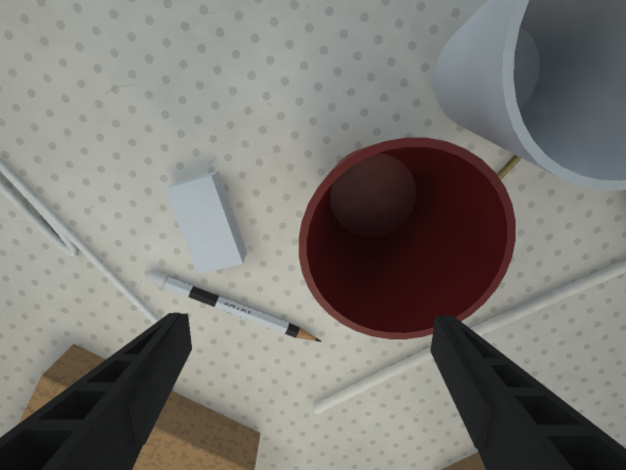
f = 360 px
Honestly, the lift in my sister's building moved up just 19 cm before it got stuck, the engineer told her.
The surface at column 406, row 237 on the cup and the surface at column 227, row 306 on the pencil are 11.6 cm apart.
